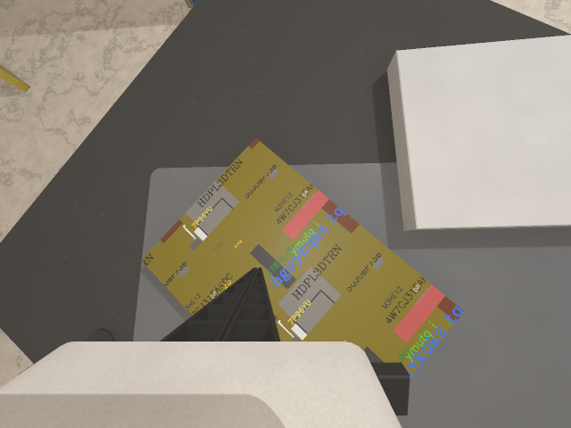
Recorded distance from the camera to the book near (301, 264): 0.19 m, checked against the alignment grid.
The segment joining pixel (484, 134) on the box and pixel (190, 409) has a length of 0.266 m.
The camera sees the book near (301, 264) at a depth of 0.19 m.
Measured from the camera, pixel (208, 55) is 0.251 m away.
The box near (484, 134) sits 0.185 m from the camera.
